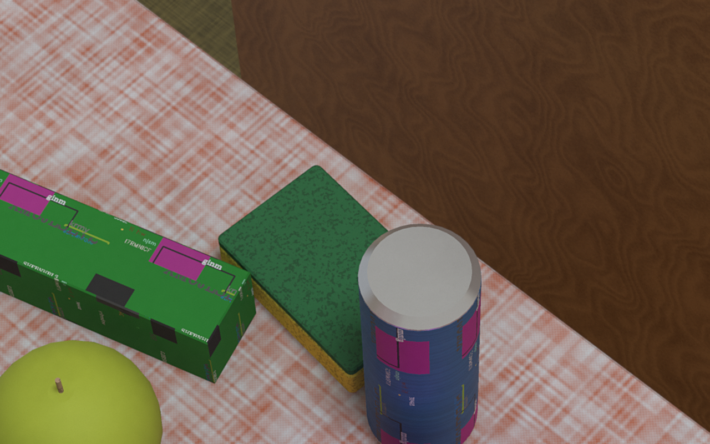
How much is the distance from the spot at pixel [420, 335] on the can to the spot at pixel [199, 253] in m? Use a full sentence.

The 3D distance between the spot at pixel [420, 335] on the can and the spot at pixel [199, 253] comes to 0.164 meters.

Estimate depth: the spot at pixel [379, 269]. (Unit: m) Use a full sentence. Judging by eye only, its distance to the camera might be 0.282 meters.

The camera is separated from the spot at pixel [379, 269] by 0.958 meters.

